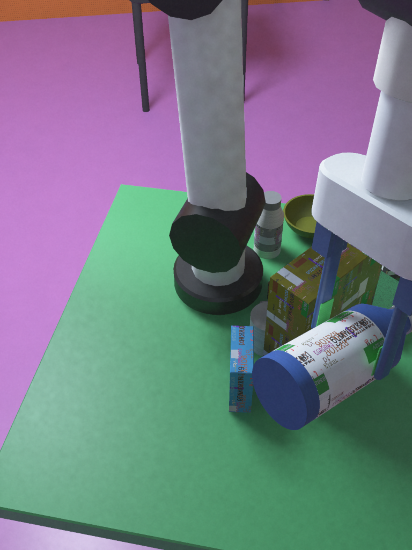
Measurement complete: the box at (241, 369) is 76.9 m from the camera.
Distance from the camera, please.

76.9 m can't be right. It looks like about 76.9 cm.

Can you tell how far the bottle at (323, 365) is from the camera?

53.8 cm

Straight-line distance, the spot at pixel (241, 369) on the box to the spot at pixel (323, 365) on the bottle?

24.1 cm

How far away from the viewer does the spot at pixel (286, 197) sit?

221.1 cm

